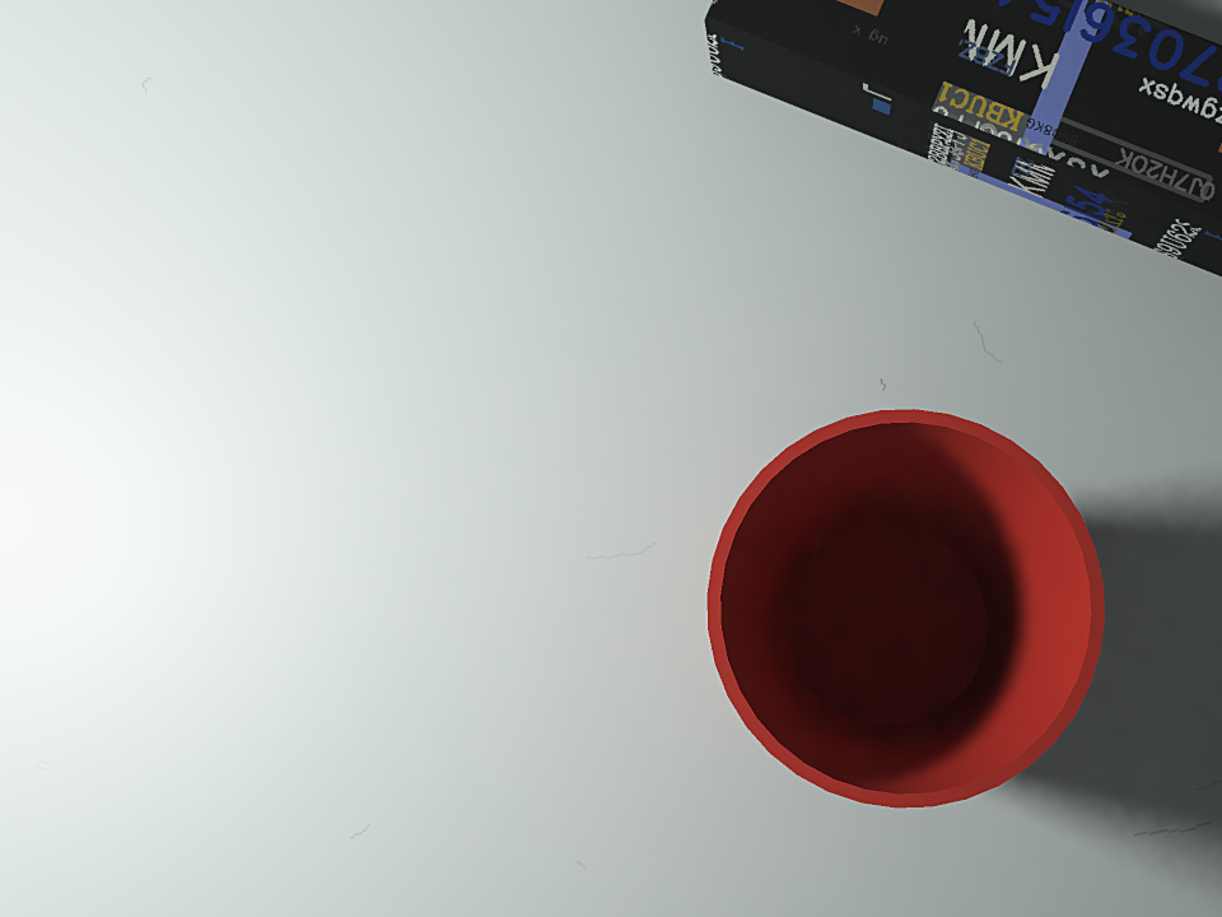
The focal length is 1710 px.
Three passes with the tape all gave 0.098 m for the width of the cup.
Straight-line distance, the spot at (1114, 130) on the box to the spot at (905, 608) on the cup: 0.158 m.
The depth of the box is 0.509 m.
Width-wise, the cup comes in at 0.098 m.
